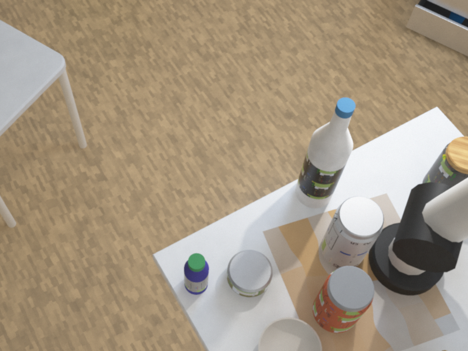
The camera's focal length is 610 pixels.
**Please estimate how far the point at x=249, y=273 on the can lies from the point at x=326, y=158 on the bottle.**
approximately 25.5 cm

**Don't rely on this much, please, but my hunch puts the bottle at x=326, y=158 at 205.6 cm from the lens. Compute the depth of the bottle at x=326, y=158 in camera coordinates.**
approximately 107.2 cm

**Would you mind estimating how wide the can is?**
approximately 8.3 cm

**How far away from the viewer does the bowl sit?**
approximately 109.8 cm

